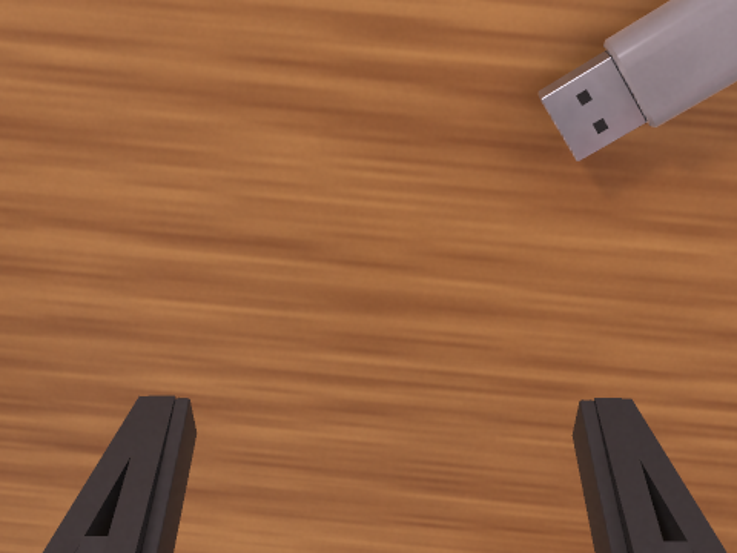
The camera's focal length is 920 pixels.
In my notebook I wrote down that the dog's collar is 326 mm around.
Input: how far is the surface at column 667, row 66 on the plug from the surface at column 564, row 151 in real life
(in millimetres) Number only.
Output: 23
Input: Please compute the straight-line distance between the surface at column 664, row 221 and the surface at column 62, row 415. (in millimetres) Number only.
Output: 118
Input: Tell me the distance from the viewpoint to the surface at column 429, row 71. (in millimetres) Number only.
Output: 146
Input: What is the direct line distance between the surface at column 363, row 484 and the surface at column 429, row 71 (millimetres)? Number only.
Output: 83
